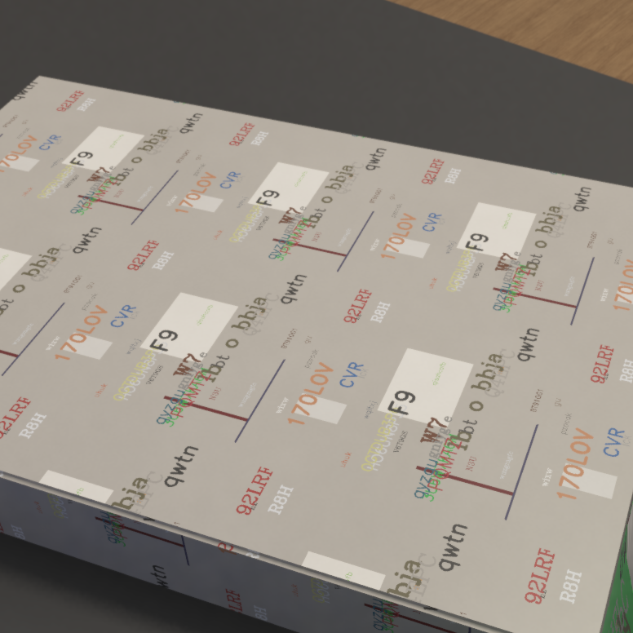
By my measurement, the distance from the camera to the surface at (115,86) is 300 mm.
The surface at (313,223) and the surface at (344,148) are 28 mm apart.
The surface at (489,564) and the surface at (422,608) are 12 mm apart.
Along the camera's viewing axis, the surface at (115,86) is 300 mm out.
